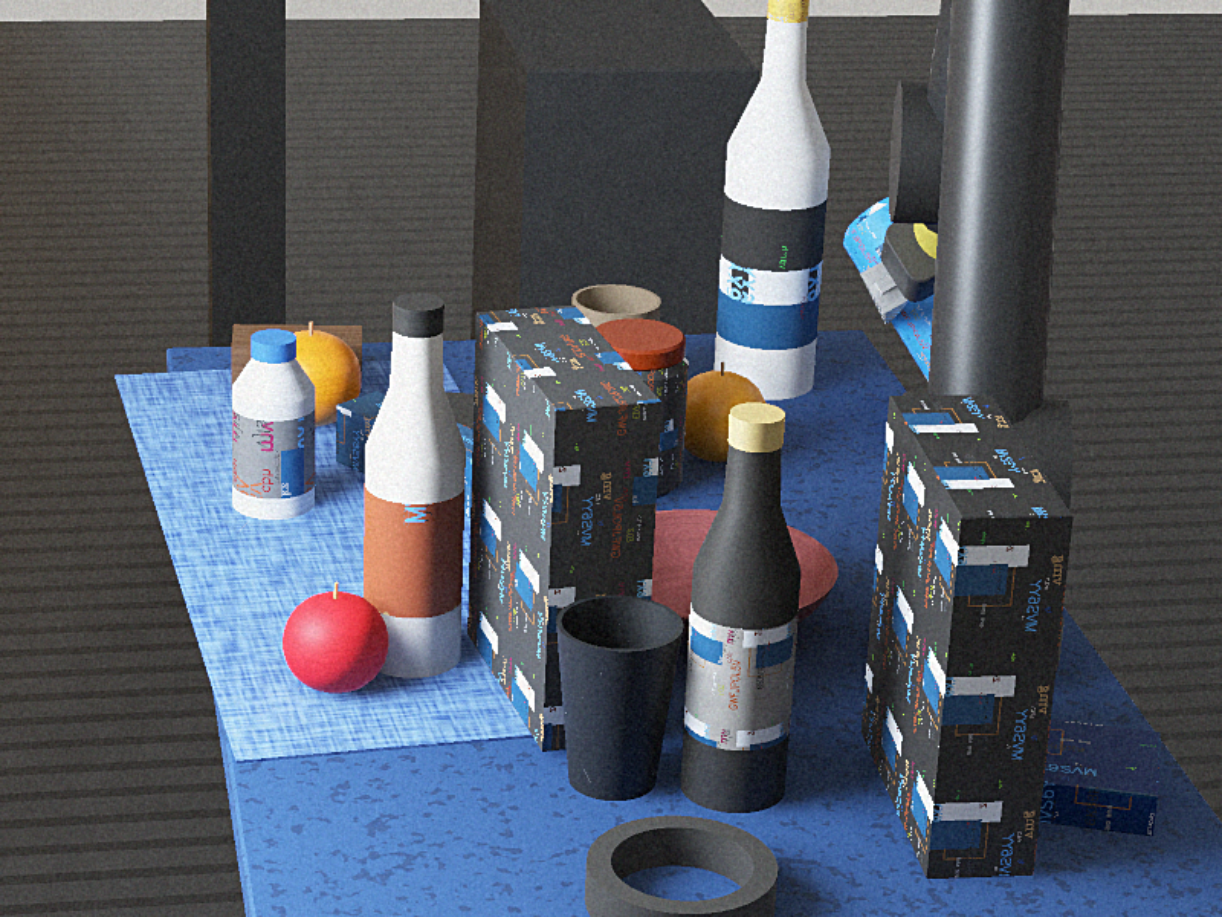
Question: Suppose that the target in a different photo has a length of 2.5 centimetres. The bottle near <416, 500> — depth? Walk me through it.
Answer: True span ≈ 23.6 cm
Edge pixels: (410, 677), (419, 294)
Apparent span = √((419 - 410)² + (677 - 294)²) = 383 px
Focal length ≈ 3070 px
Distance = focal length · true span / apparent span = 3070 · 23.6 / 383 = 189.2 cm
